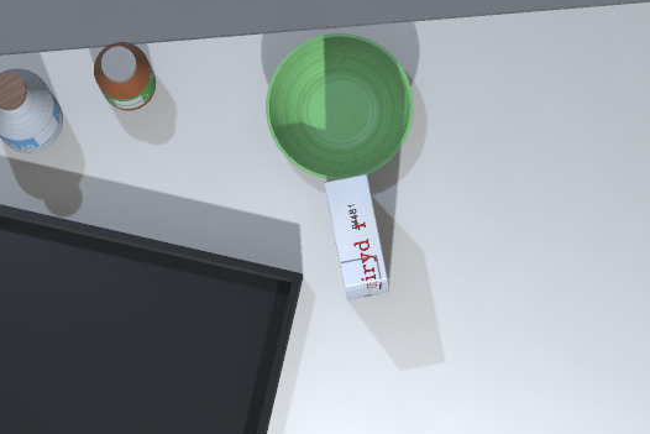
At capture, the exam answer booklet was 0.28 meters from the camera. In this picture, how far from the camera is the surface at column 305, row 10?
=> 5.04 meters
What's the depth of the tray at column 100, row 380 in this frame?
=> 4.1 meters
